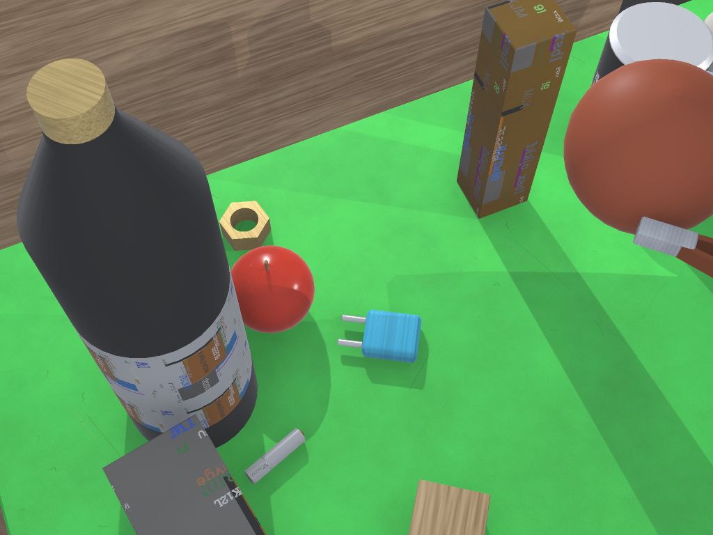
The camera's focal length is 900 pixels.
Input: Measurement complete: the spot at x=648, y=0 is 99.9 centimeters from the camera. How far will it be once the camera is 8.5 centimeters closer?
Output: 91.4 centimeters.
